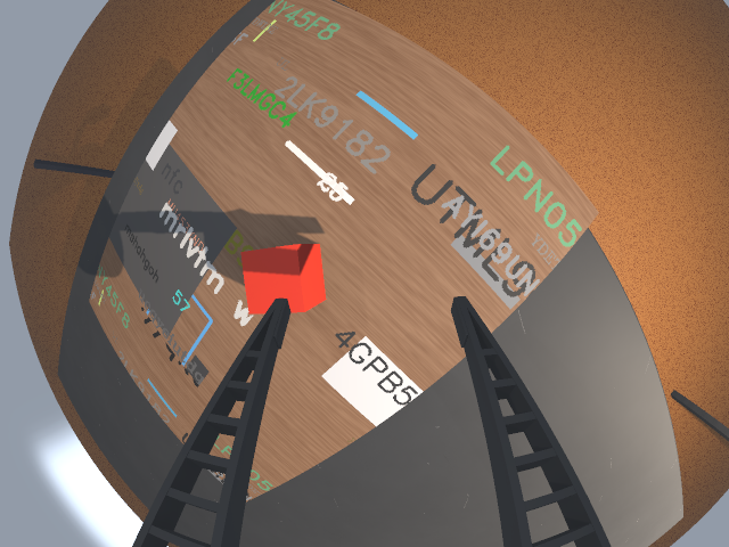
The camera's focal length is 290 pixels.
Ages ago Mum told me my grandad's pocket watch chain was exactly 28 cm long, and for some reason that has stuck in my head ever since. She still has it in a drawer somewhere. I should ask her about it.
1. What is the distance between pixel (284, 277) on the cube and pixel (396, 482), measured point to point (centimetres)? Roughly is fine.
17
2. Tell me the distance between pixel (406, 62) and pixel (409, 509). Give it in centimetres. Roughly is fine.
33
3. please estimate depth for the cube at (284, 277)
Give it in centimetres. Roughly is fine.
14
